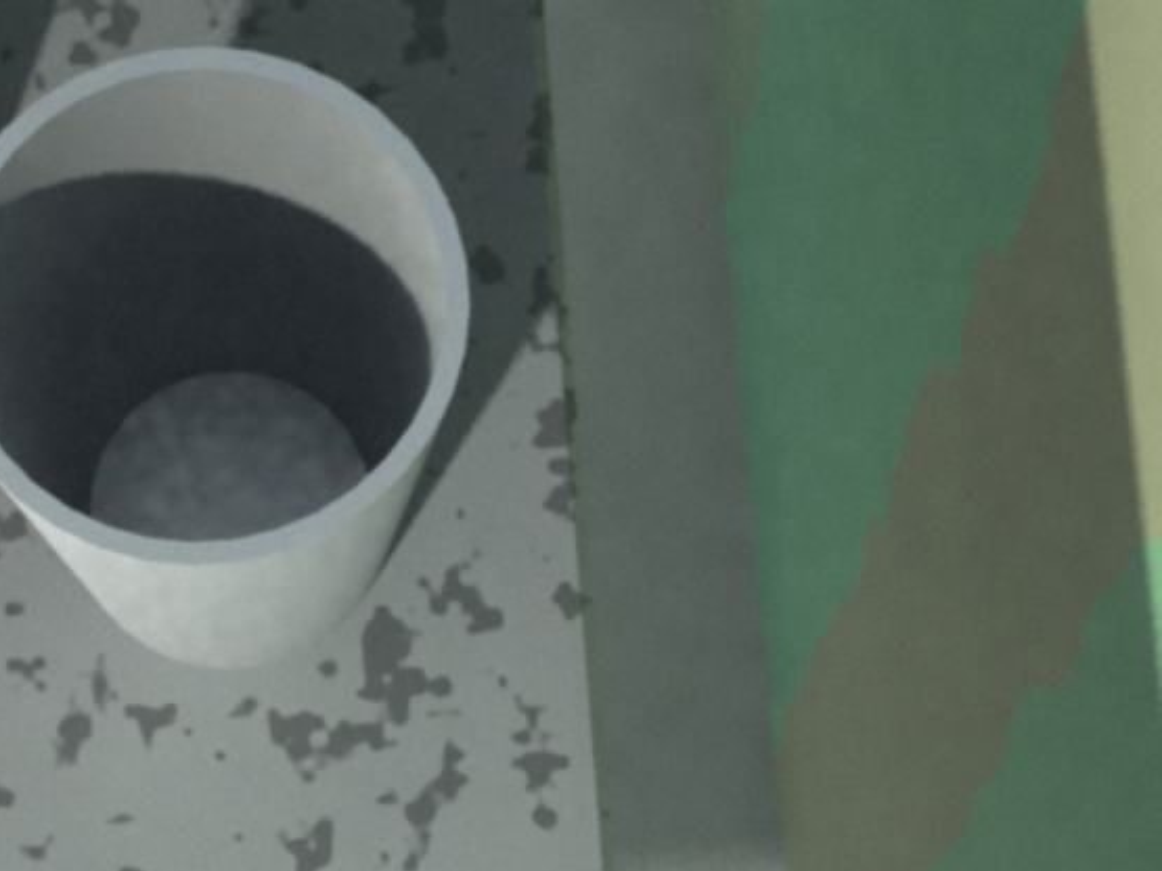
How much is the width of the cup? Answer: 6.9 centimeters.
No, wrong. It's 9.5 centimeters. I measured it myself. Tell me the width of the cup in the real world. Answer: 9.5 centimeters.
